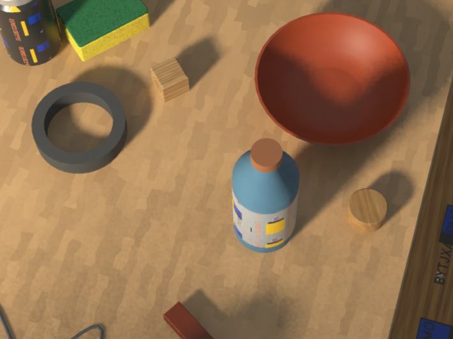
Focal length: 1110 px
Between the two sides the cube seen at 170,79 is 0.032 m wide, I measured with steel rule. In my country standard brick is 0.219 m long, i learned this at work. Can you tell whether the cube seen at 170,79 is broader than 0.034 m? no
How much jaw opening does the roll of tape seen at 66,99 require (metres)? 0.089 m
